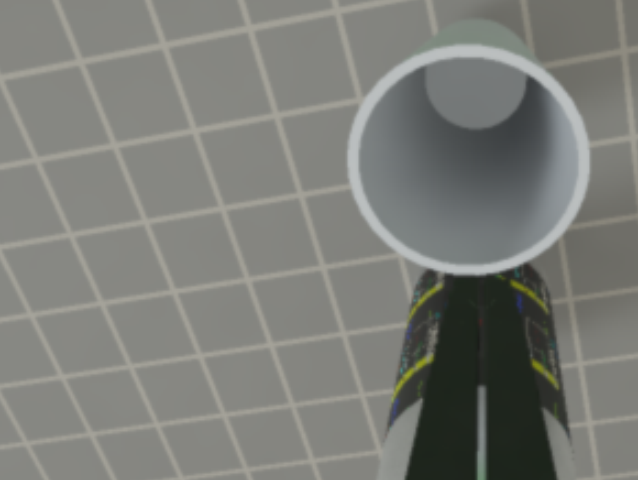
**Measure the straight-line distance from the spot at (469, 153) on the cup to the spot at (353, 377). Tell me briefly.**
Close to 144 millimeters.

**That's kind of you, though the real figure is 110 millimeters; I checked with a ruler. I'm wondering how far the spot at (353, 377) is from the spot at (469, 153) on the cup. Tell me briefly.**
110 millimeters

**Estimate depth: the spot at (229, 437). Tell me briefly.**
Depth: 314 millimeters.

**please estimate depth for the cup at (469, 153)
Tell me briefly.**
219 millimeters from the camera.

